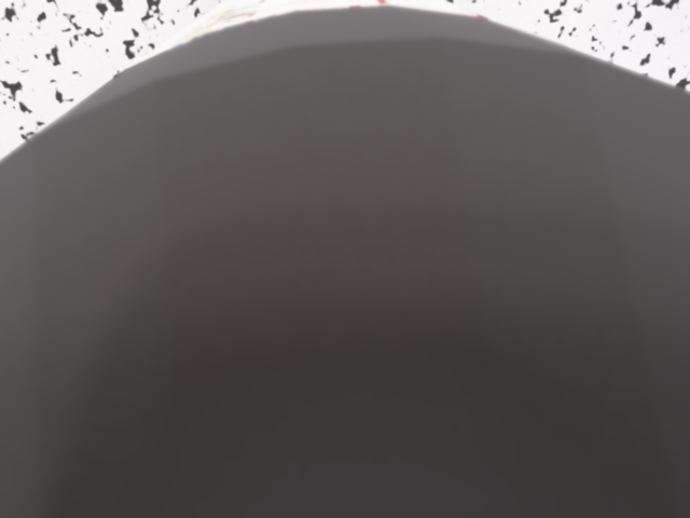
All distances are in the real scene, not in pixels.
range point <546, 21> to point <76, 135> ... 118 millimeters.
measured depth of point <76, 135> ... 23 millimeters.
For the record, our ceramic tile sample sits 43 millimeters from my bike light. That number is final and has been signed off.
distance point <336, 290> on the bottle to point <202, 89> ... 10 millimeters.
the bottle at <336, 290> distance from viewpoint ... 18 millimeters.
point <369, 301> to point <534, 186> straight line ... 7 millimeters.
